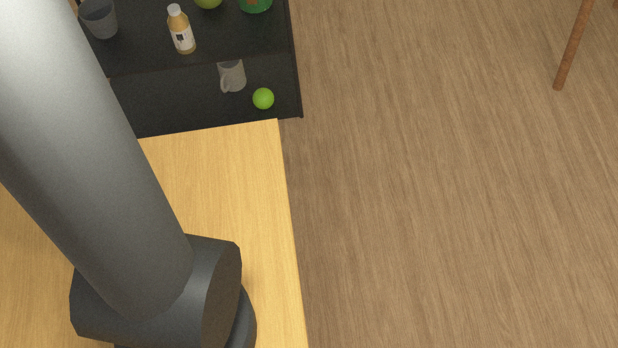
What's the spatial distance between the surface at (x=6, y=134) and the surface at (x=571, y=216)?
roughly 1595 millimeters
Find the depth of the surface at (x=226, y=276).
roughly 610 millimeters
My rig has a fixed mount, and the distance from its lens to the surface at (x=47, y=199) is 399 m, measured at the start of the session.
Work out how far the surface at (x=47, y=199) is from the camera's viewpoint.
399 m can't be right. It looks like about 399 millimeters.
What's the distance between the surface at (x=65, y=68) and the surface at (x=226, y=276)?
roughly 308 millimeters
